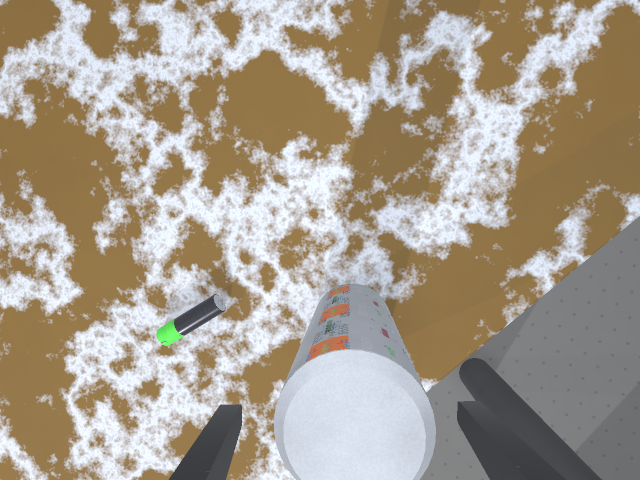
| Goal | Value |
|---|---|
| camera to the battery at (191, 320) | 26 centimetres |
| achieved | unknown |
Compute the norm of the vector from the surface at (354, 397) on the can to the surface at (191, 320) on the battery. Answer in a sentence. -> The distance is about 16.4 centimetres.
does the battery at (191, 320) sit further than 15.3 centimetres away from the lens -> yes
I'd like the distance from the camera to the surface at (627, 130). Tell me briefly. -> About 21.9 centimetres.
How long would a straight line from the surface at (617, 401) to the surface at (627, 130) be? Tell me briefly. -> About 109.9 centimetres apart.
